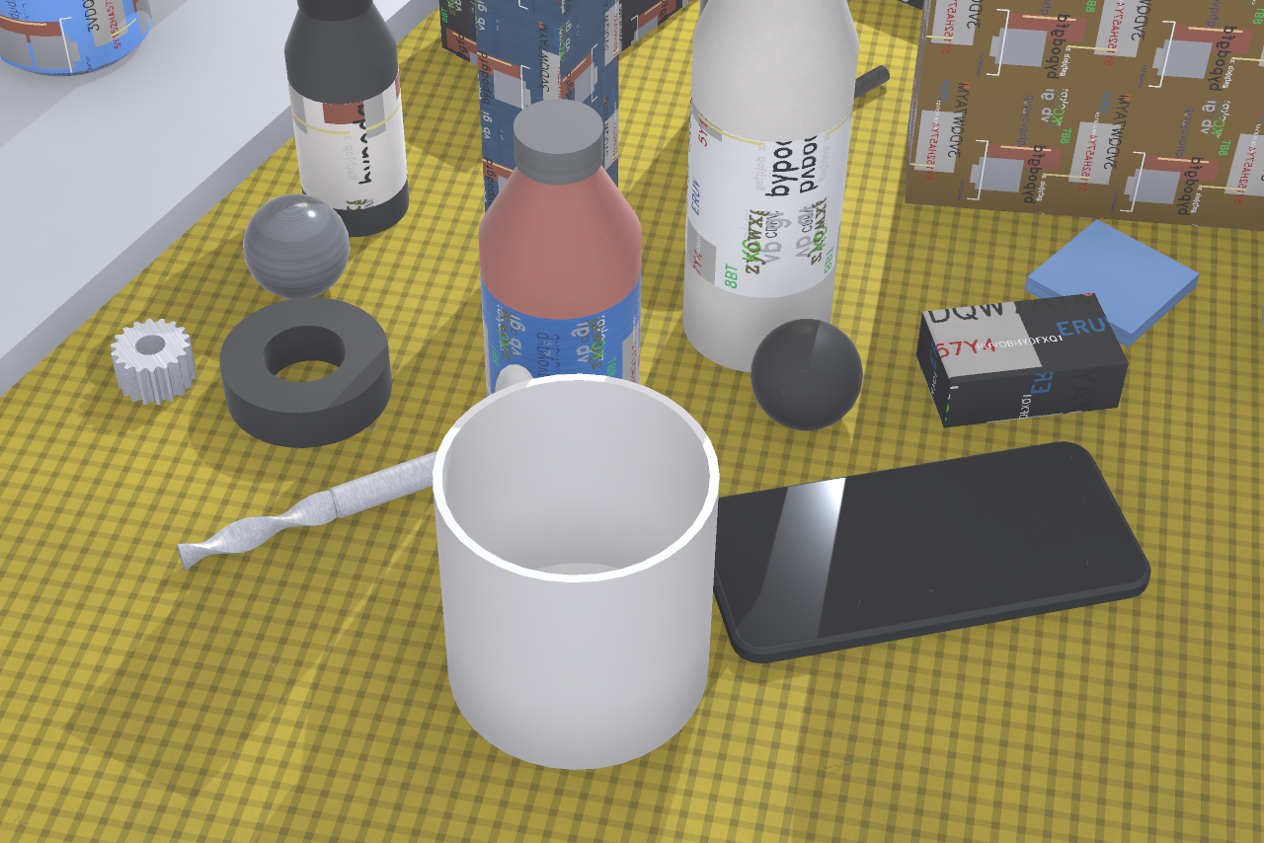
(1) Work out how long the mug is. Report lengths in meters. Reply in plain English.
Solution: It measures roughly 0.131 m.
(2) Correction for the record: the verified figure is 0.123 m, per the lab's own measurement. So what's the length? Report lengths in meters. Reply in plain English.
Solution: It's 0.123 m long.
